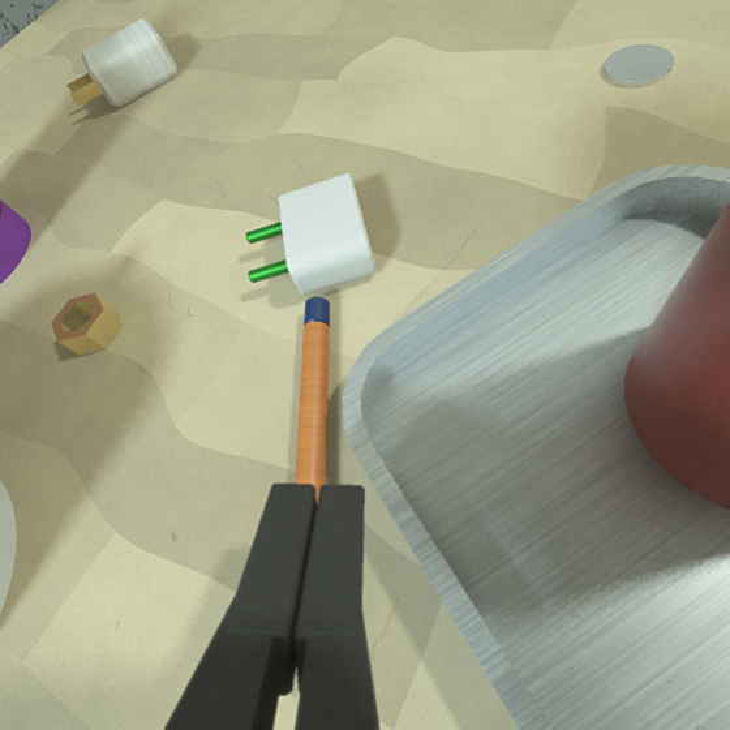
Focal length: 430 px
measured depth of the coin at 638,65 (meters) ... 0.165
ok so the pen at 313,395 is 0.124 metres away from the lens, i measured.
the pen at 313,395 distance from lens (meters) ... 0.124
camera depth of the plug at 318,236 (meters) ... 0.14
